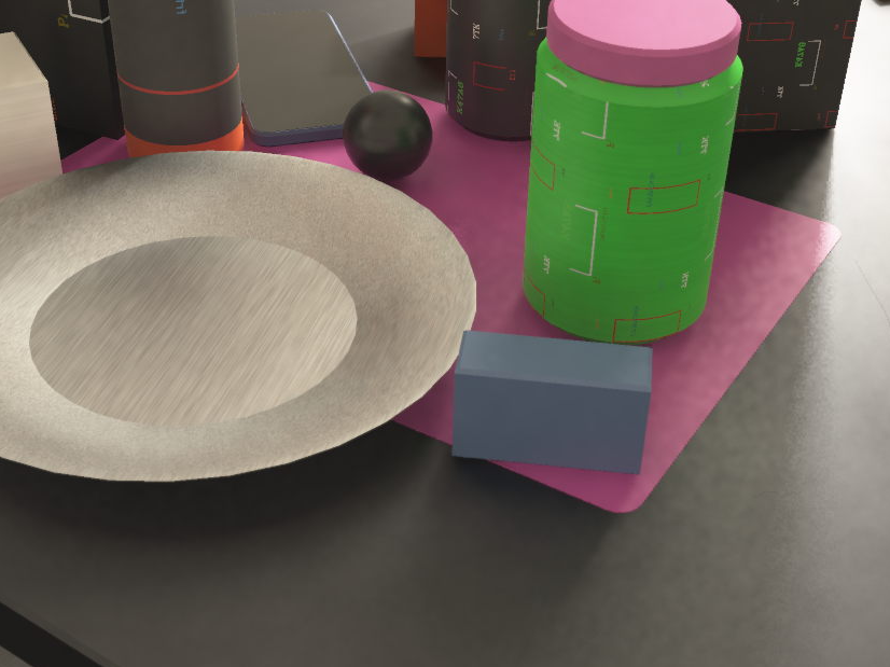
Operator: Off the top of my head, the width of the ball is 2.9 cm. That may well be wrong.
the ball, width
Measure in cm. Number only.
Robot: 4.1
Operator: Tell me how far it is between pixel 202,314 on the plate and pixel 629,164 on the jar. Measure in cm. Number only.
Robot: 18.8
